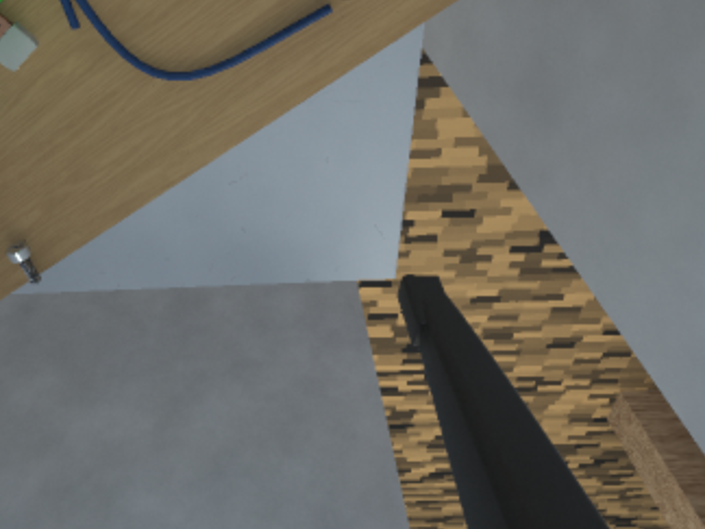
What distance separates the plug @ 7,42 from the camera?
That's 32.4 centimetres.
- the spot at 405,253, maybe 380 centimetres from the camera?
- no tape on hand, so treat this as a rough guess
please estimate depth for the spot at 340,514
I'd say 62.3 centimetres.
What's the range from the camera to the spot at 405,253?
That's 174.6 centimetres.
